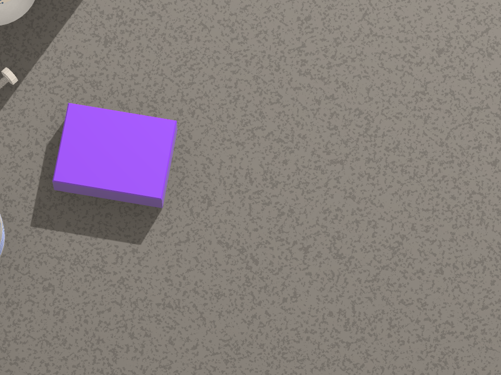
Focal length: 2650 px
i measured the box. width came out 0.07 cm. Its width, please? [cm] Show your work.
0.07 cm can't be right, so I'll go by the picture.
Depth ≈ 172.6 cm
Opposite edges: (59, 146), (170, 164)
Size in the image = √((170 − 59)² + (164 − 146)²) = 112 px
Physical size = depth × size in the image ÷ focal length = 172.6 × 112 ÷ 2650 = 7.3 cm
